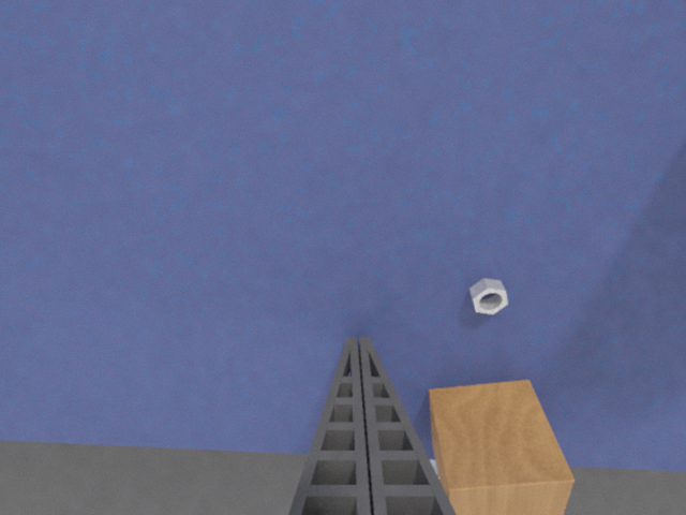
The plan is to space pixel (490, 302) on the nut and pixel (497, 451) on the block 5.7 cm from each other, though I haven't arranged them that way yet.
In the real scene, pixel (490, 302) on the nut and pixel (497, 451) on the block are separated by 4.9 cm, point to point.
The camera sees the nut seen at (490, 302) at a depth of 12.6 cm.
